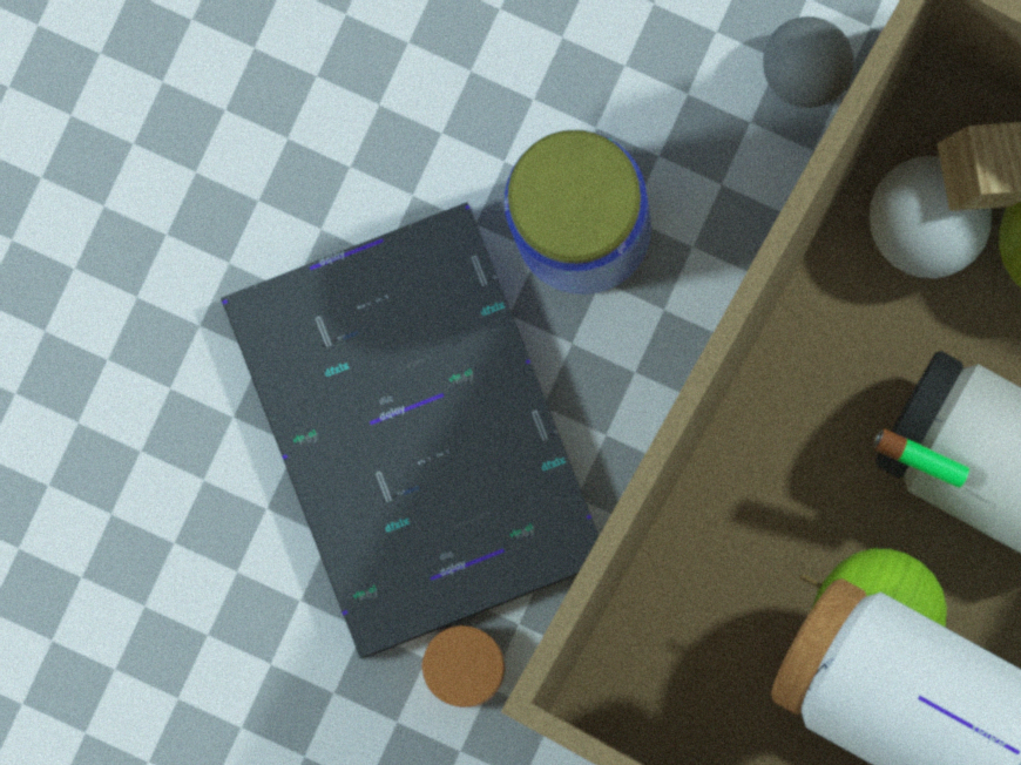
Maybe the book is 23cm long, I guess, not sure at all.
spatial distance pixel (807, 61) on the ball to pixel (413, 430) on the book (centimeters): 25
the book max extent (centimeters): 18
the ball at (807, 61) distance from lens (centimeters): 204
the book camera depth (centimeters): 205
